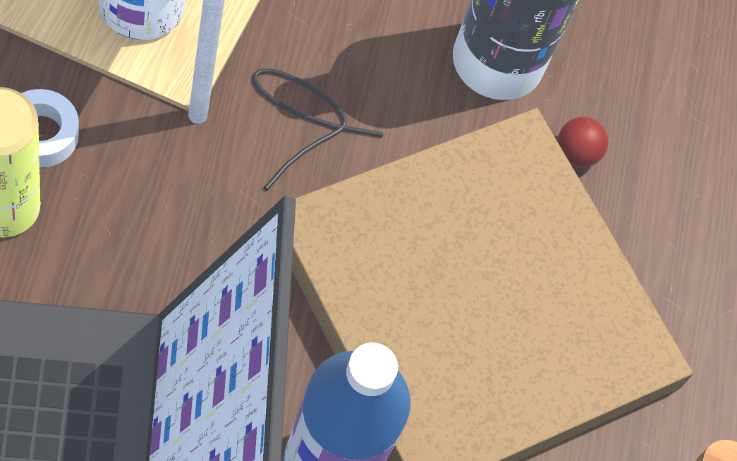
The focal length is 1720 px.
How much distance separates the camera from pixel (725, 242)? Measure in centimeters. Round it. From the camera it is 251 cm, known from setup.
251 cm
